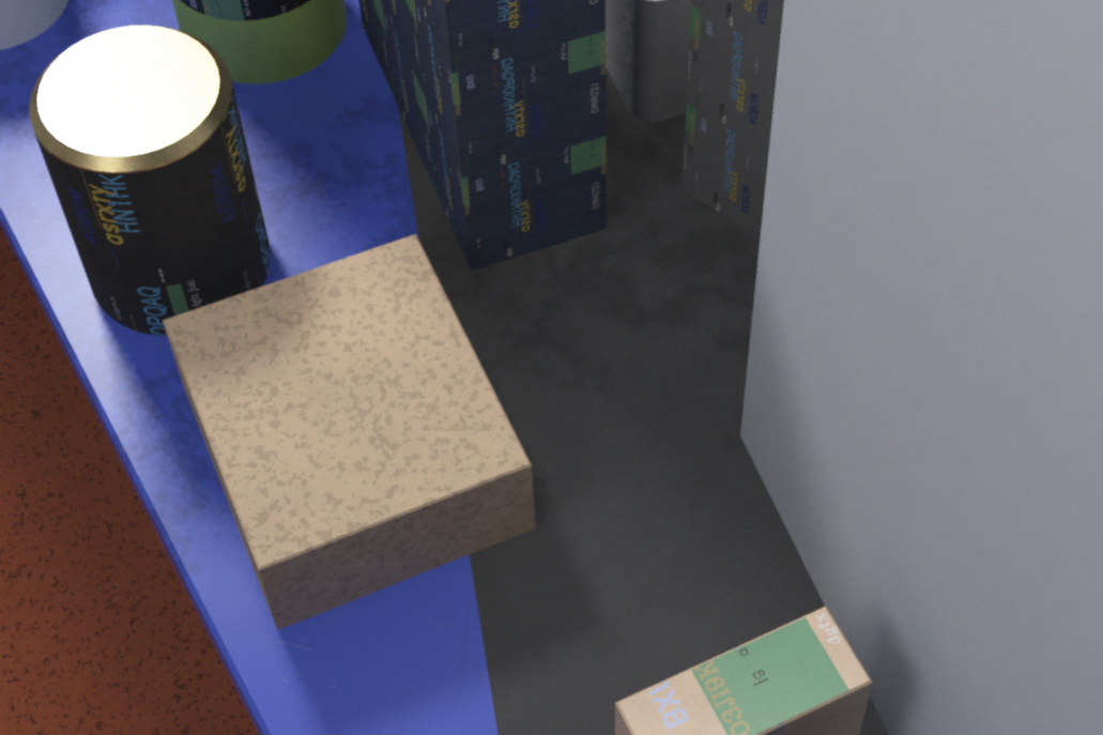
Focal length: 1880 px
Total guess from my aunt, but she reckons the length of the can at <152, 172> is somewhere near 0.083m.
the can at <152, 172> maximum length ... 0.113m
